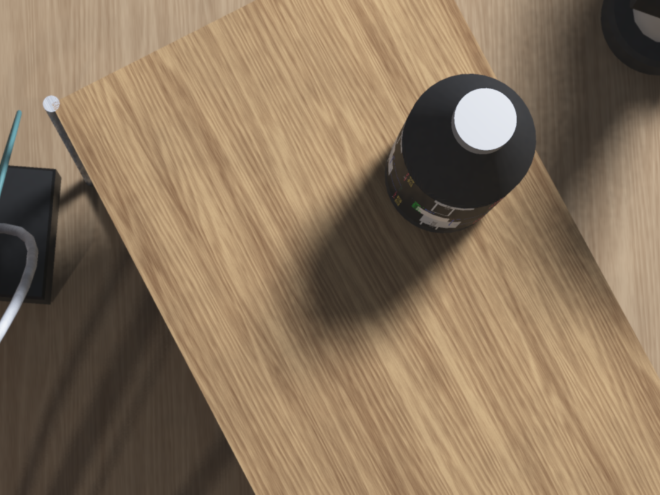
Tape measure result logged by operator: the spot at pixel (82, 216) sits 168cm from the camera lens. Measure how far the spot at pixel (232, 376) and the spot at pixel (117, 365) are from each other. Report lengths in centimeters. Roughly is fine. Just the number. 39
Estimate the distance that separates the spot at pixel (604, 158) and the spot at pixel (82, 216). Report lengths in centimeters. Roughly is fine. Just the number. 47
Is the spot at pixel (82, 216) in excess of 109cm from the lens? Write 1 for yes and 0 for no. 1
